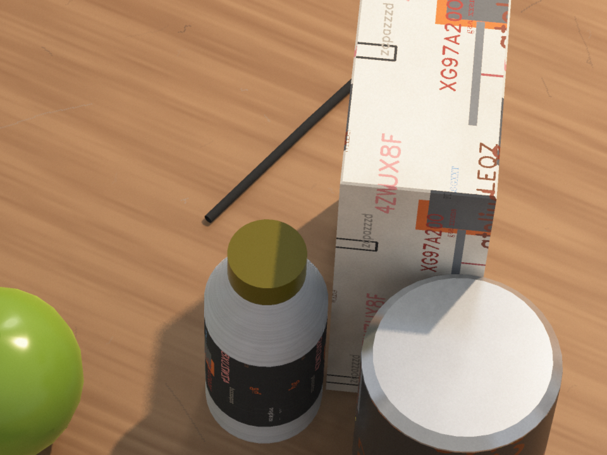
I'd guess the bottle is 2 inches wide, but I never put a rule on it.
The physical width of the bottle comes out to 1.9 inches.
